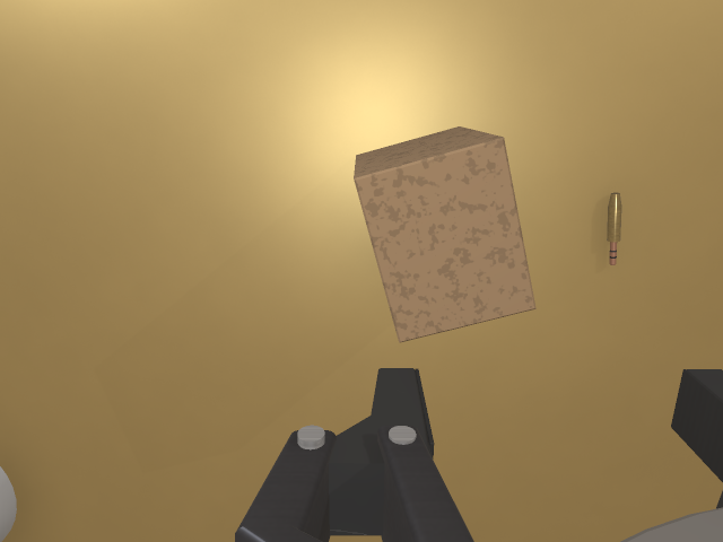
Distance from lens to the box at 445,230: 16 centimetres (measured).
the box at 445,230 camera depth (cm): 16
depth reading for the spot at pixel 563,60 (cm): 21.5
